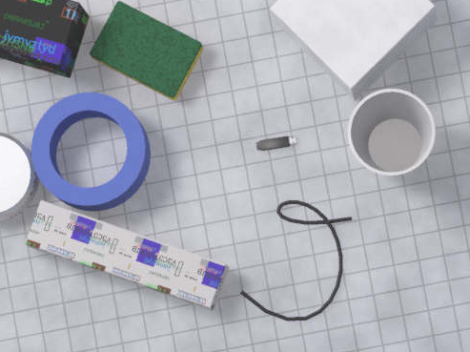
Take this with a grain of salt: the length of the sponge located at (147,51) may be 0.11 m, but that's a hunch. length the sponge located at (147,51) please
approx. 0.1 m

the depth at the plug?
approx. 3.17 m

